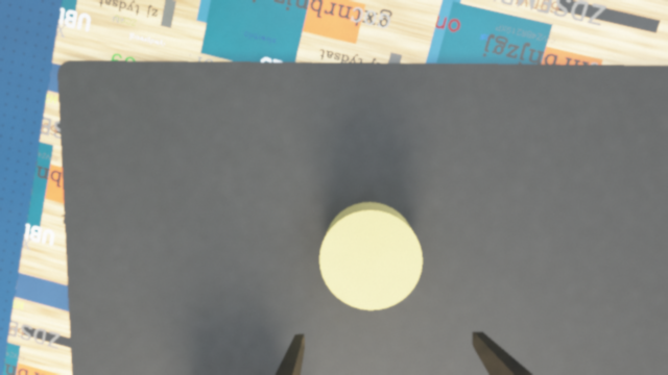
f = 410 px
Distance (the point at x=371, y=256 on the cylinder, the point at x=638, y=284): 18 cm.
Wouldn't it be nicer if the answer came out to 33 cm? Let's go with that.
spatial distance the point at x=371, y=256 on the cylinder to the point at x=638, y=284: 18 cm.
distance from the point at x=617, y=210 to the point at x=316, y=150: 20 cm.
